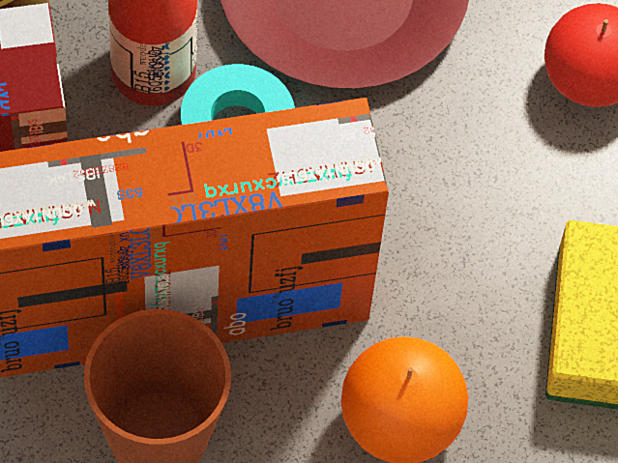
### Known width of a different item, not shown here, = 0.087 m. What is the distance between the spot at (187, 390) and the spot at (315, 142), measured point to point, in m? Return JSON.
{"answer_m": 0.17}

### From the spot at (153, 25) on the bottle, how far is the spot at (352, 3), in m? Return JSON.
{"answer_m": 0.16}

